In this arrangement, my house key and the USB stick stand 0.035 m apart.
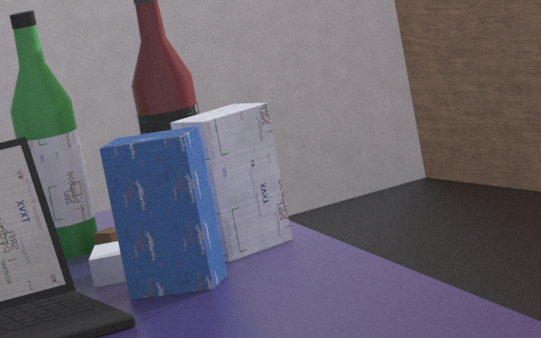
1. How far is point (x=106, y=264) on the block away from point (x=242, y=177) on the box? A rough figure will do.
About 0.2 m
